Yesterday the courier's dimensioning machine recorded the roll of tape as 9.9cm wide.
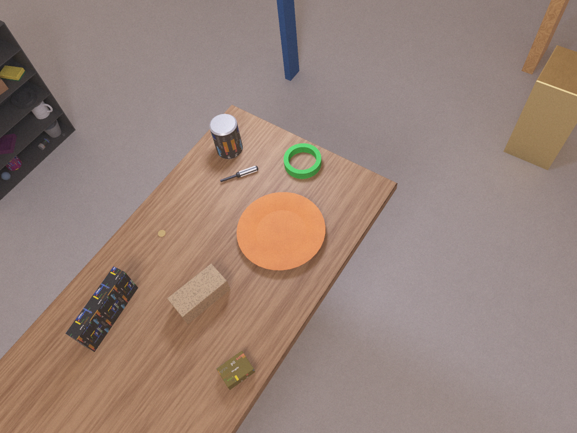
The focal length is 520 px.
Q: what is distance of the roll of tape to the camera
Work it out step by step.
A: Actual size = 9.9 cm, as given
Opposite edges: (283, 161), (320, 161)
Size in the image = 320 − 283 = 37 px
Depth = focal length × actual size / size in the image = 520 × 9.9 / 37 = 139.1 cm
